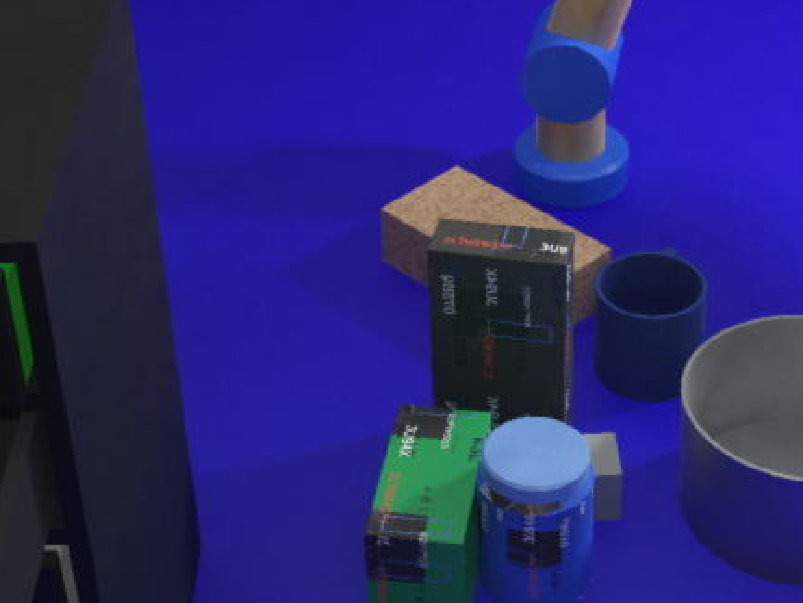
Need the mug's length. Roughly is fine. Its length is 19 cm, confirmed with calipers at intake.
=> 19 cm.
